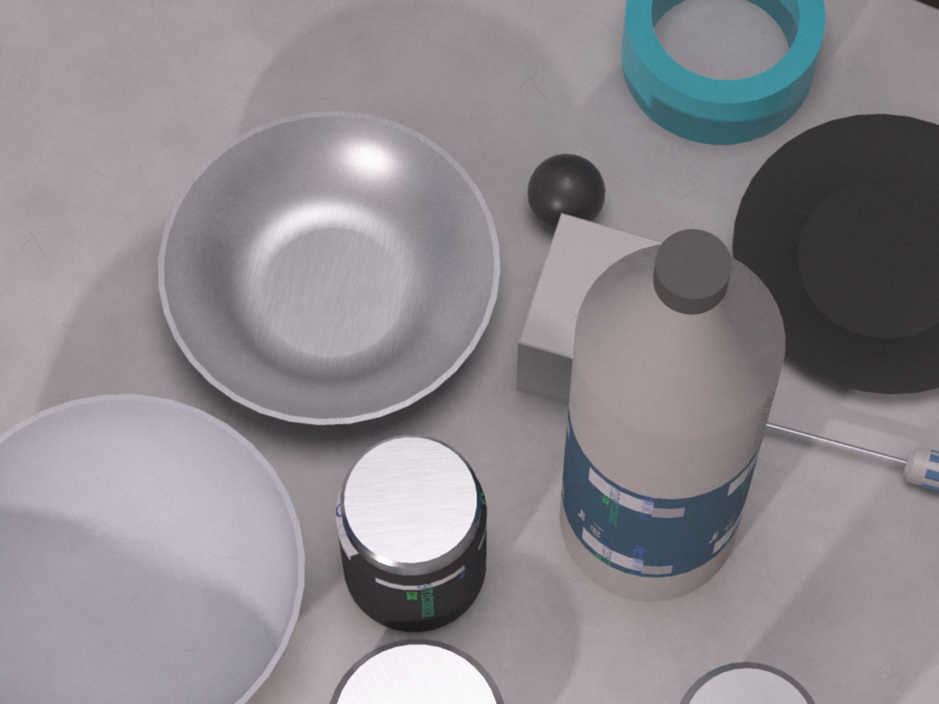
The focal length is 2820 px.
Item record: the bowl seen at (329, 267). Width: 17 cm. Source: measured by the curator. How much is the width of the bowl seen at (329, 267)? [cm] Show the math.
Actual size = 17.0 cm (as stated)
There's nothing to calculate: the width is 17.0 cm.
